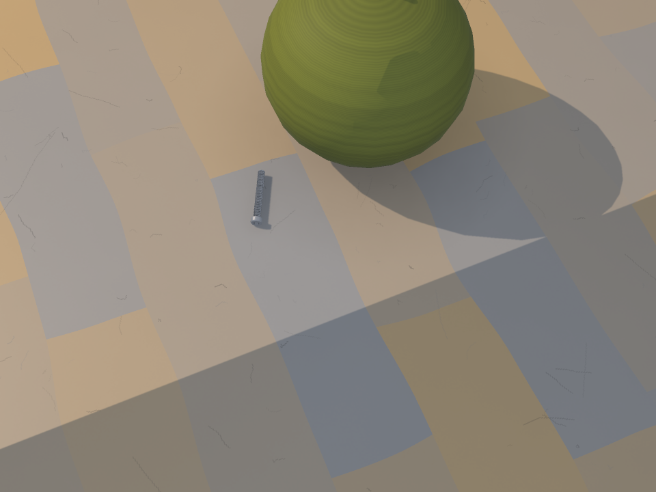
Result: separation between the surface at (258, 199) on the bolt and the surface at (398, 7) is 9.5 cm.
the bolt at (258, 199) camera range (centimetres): 32.7
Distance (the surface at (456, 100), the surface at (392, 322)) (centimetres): 8.6
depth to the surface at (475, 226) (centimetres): 32.6
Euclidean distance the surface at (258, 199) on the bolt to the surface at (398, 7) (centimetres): 9.5
